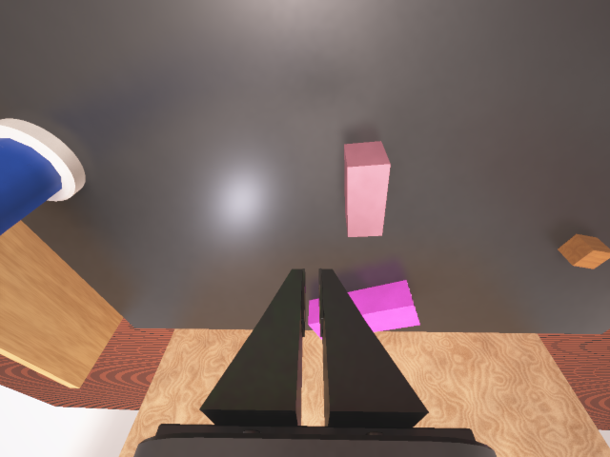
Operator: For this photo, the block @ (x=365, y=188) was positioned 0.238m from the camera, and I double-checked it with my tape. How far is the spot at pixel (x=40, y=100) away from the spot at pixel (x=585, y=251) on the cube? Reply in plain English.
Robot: Straight line: 0.608m.
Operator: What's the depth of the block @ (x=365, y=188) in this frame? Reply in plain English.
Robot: The stated value is 0.238m.
